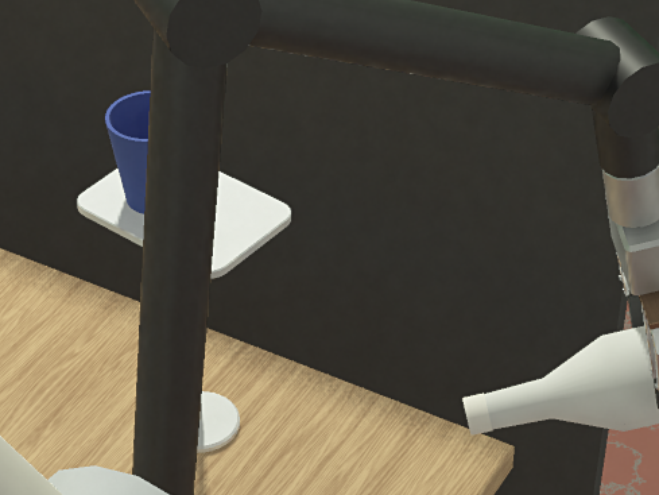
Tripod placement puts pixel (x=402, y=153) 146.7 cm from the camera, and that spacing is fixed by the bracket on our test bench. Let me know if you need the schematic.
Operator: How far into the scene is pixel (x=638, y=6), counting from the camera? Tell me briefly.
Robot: Depth: 128.1 cm.
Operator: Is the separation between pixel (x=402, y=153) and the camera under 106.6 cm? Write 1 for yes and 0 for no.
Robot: 0
